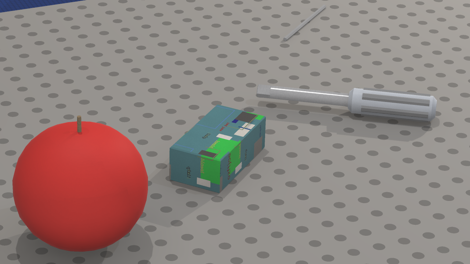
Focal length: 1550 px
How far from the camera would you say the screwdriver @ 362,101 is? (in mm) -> It's roughly 1115 millimetres from the lens.
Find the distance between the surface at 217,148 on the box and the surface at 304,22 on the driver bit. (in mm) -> I get 265 millimetres.
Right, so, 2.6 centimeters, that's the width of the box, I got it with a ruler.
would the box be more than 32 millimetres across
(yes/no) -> no
